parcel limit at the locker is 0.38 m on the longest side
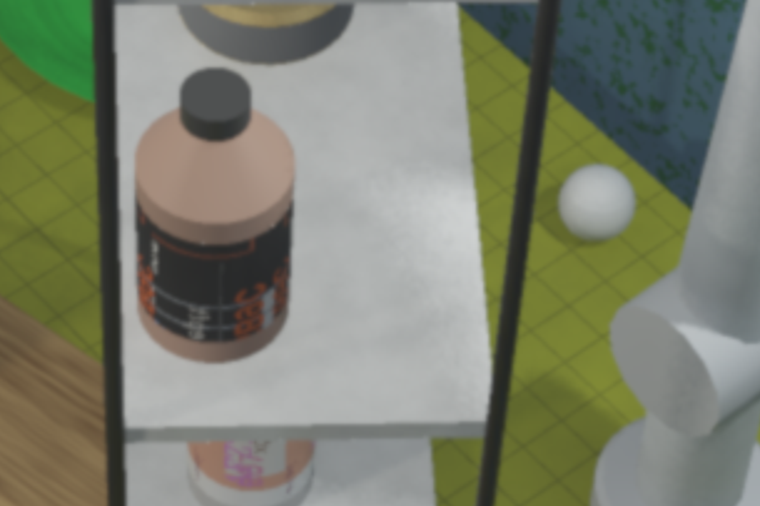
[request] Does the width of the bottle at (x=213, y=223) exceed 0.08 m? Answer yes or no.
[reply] no
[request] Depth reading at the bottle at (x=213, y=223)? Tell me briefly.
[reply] The scene depth at the bottle at (x=213, y=223) is 1.39 m.
